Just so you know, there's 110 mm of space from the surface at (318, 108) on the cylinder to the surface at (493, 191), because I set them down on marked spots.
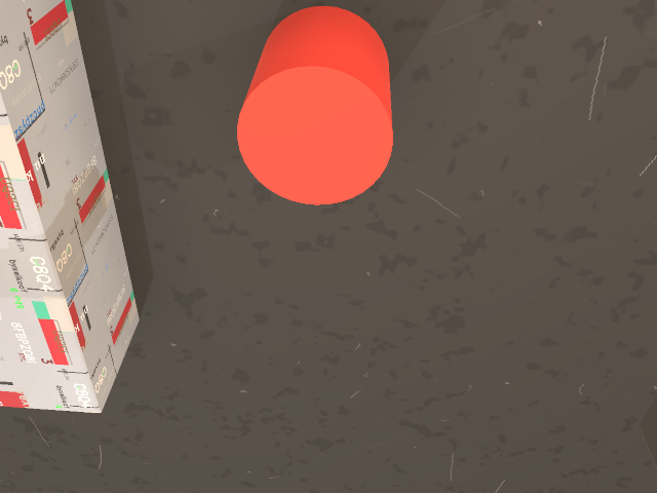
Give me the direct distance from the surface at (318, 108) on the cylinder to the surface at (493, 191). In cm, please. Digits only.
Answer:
11
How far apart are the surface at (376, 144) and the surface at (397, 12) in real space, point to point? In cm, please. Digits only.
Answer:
5.9
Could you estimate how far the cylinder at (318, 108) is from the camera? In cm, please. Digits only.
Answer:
18.4
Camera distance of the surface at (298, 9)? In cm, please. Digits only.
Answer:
21.9
